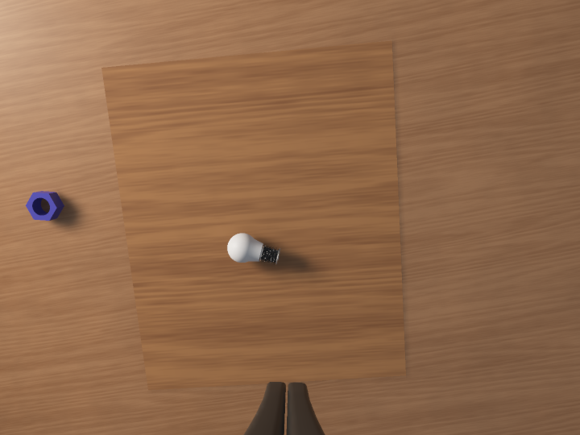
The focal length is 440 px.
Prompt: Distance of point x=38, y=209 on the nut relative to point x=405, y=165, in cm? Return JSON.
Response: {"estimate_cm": 34.8}

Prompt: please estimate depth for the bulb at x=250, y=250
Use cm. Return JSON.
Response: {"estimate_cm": 40.1}

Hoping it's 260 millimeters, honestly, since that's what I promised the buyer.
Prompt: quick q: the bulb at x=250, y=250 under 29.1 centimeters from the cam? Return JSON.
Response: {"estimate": false}

